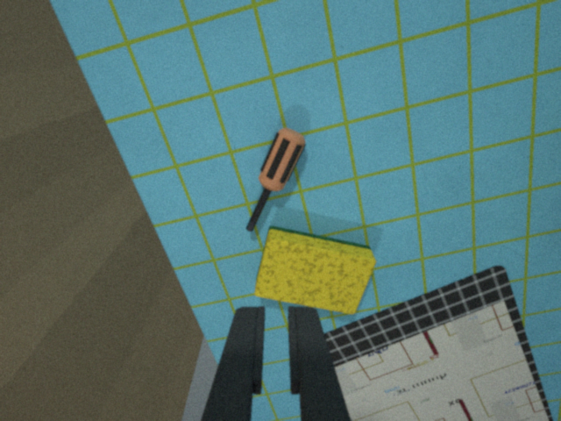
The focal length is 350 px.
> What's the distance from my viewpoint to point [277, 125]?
28.2 cm
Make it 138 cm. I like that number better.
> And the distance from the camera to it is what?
28.2 cm
